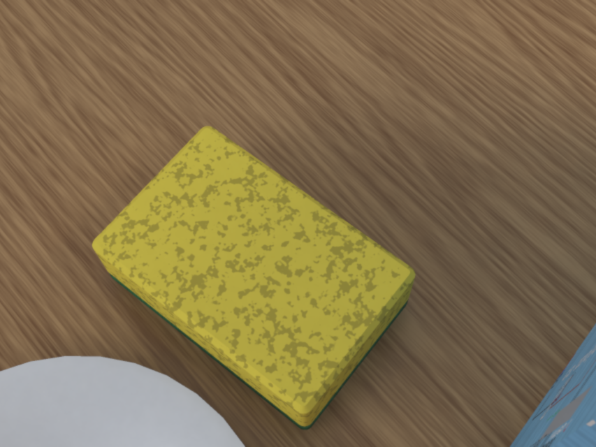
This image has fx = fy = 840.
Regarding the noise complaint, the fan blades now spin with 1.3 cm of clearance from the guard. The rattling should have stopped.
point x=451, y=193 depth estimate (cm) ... 34
